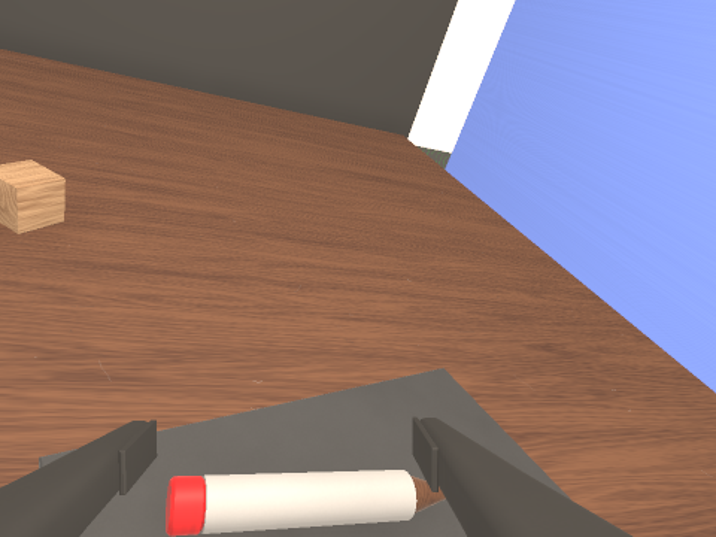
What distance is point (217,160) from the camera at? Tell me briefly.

The camera sees point (217,160) at a depth of 560mm.

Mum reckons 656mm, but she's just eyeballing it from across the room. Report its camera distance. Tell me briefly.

Along the camera's viewing axis, point (217,160) is 560mm out.

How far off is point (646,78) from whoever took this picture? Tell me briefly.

The camera sees point (646,78) at a depth of 680mm.

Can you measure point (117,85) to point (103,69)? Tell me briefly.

A straight line from point (117,85) to point (103,69) would be 78mm long.

